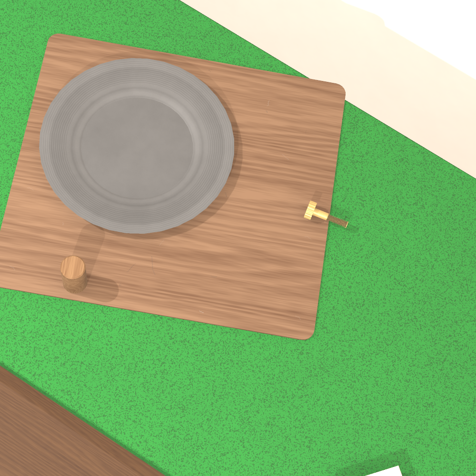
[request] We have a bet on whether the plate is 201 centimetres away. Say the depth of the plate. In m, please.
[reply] 1.47 meters or so.
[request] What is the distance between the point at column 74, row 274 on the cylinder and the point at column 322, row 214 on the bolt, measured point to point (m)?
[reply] They're about 0.33 meters apart.
